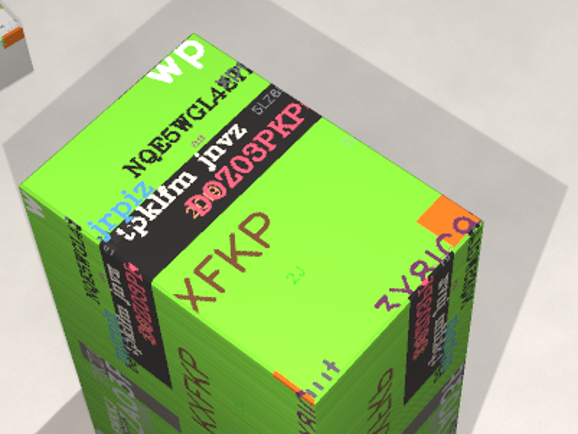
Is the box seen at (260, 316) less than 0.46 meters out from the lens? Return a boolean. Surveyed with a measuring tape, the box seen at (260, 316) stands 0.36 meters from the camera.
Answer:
True.
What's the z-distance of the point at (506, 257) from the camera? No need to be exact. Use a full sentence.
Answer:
In camera coordinates, the point at (506, 257) has a depth of 0.56 meters.
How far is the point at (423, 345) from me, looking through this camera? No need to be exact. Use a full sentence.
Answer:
The point at (423, 345) is at a depth of 0.39 meters.
